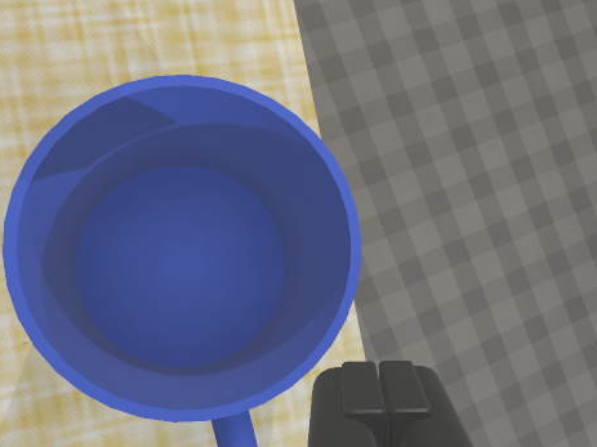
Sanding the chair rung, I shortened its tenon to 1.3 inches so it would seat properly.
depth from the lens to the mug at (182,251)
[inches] ~10.1 inches.
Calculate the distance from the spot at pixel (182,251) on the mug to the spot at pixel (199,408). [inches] ~4.3 inches.
